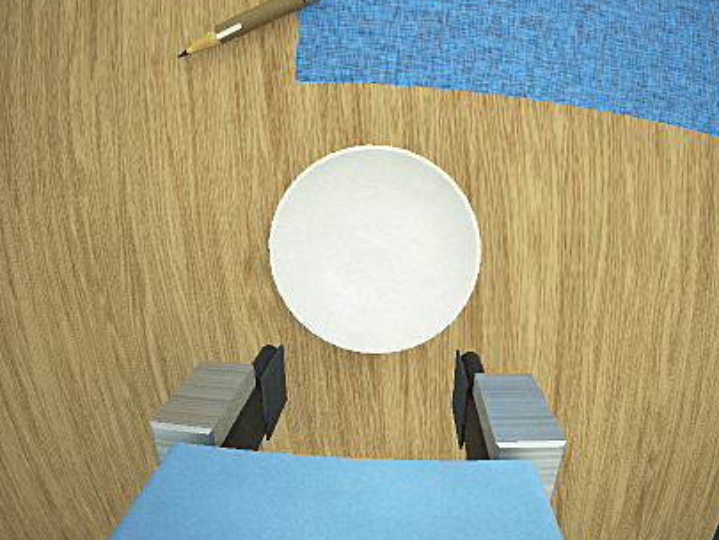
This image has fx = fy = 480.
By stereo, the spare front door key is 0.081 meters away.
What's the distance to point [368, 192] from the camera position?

0.398 meters

